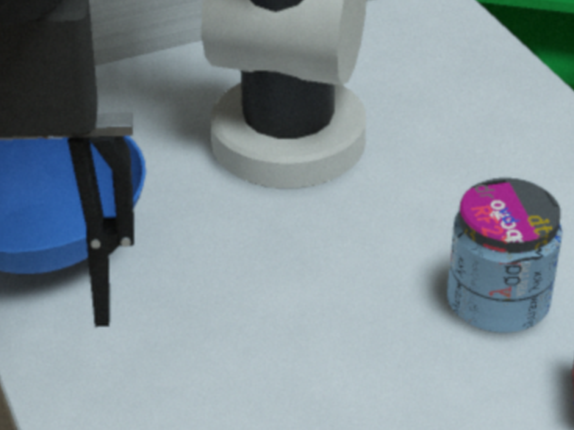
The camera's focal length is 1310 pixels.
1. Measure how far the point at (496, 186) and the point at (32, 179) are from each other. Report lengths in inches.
16
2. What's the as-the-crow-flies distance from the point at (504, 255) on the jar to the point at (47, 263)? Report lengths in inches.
13.7
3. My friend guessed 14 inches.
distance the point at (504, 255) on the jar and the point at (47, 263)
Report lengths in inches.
13.7
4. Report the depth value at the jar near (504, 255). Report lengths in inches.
37.3
